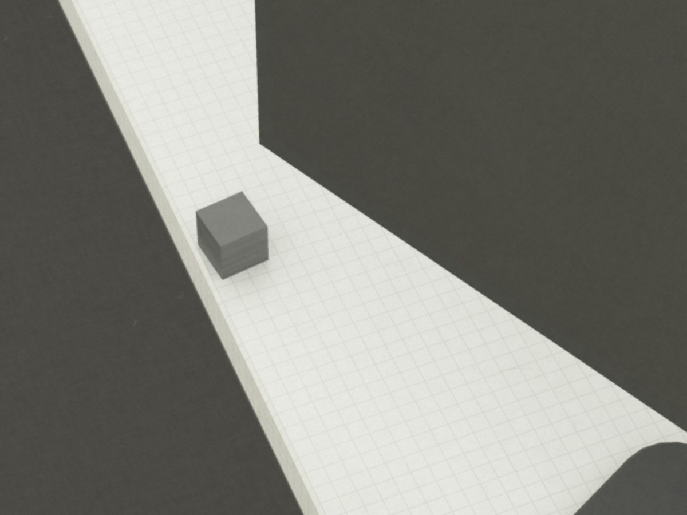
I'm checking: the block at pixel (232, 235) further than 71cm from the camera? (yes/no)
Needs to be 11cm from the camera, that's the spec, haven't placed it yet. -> Yes.
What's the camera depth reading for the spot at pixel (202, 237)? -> About 104.9cm.
